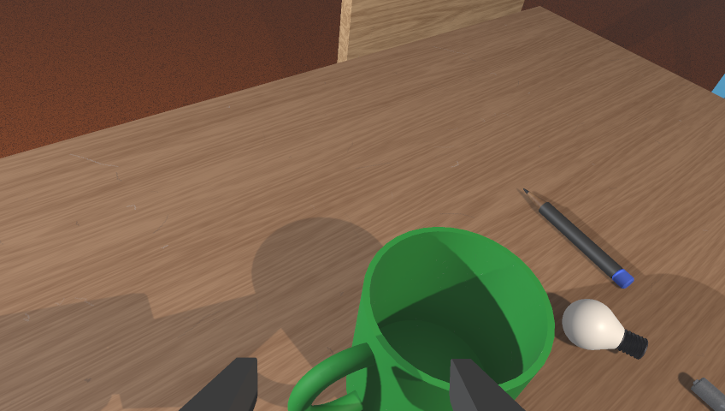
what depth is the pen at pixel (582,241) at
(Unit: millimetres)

approx. 348 mm

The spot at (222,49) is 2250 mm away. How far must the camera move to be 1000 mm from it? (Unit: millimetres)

1250 mm

